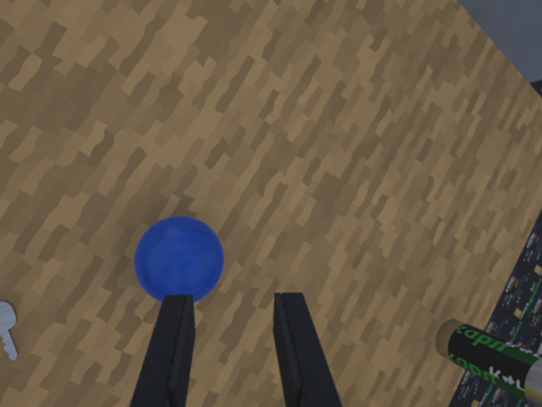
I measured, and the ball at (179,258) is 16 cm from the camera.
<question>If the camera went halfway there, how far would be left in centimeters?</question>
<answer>8 cm</answer>
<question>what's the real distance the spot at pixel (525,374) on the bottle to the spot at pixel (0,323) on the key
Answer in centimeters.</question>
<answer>roughly 34.1 cm</answer>
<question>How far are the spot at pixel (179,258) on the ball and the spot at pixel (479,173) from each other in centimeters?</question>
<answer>roughly 28.7 cm</answer>
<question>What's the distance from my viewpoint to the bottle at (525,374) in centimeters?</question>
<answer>roughly 24.5 cm</answer>
